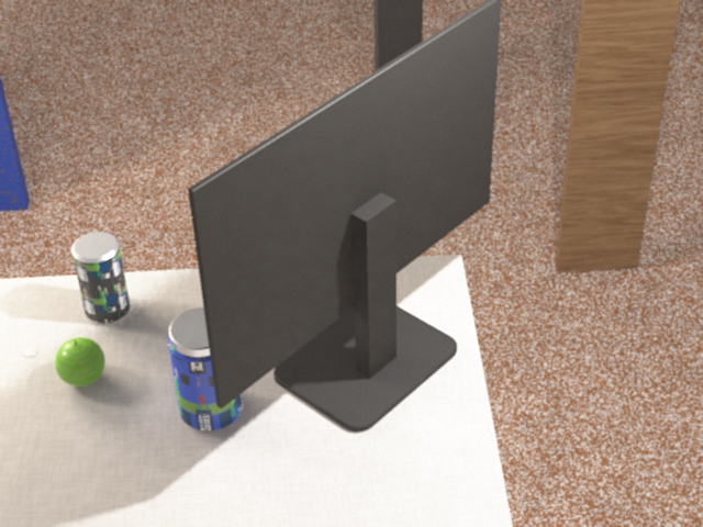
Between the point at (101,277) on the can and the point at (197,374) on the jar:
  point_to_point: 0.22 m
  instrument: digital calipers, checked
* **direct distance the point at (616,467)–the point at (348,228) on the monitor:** 1.04 m
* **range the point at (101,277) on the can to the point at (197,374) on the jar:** 0.22 m
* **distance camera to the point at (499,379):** 2.35 m
